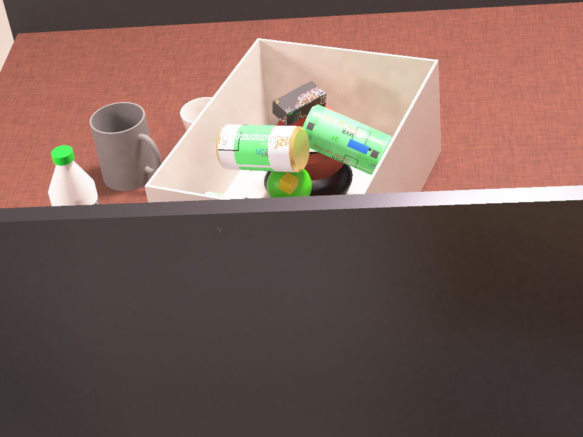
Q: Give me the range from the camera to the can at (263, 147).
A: Somewhere near 177 cm.
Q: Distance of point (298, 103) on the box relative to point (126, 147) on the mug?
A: They're about 28.3 cm apart.
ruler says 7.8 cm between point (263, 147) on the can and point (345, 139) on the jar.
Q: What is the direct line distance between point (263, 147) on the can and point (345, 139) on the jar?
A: It's 7.8 cm, as stated.
